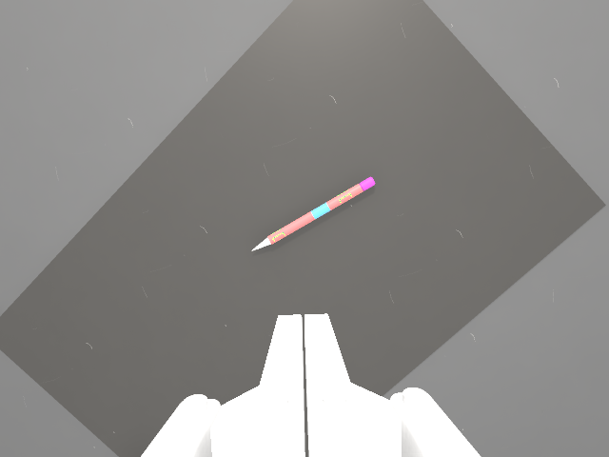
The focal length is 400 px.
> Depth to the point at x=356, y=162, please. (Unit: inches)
14.5 inches.
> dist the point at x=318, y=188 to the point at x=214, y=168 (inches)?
3.9 inches.
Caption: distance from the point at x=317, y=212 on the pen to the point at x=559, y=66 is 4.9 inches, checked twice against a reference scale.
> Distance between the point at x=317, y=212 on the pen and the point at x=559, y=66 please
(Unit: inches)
4.9 inches.
